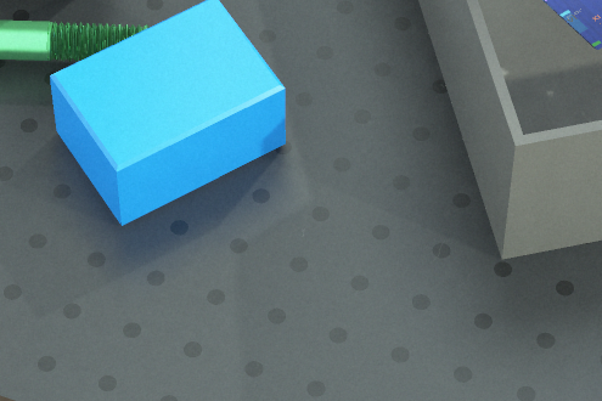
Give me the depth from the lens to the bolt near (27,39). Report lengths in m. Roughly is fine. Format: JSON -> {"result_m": 1.06}
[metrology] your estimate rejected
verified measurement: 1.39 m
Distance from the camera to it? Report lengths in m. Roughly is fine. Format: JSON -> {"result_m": 1.39}
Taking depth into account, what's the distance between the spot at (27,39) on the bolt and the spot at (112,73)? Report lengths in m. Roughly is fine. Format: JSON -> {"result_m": 0.07}
